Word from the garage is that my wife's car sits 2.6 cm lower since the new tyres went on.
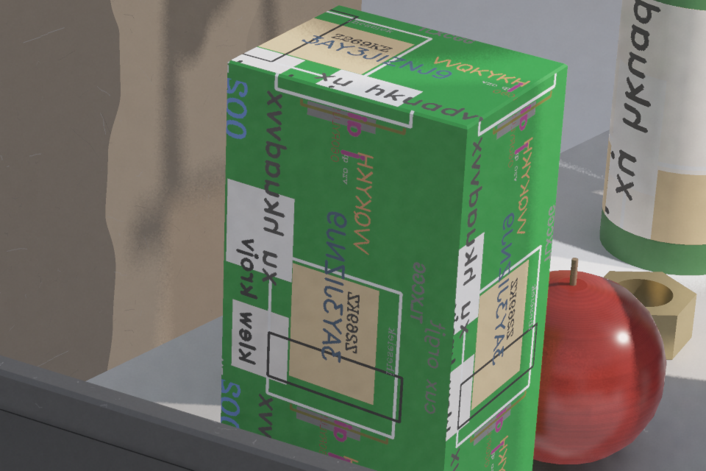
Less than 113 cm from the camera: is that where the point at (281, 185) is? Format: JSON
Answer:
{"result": true}
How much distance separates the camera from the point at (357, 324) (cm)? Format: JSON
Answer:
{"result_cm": 75}
